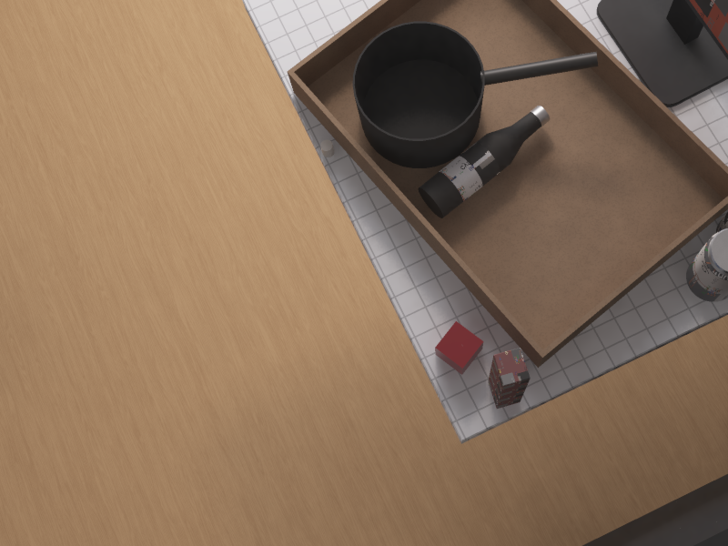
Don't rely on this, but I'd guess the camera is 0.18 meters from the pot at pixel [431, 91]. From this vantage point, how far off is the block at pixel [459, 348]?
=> Estimated at 1.48 meters.
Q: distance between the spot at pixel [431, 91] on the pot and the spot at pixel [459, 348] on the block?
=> Just about 0.44 meters.
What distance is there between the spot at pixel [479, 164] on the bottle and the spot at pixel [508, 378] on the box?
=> About 0.38 meters apart.
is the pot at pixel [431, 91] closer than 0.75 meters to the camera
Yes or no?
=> No
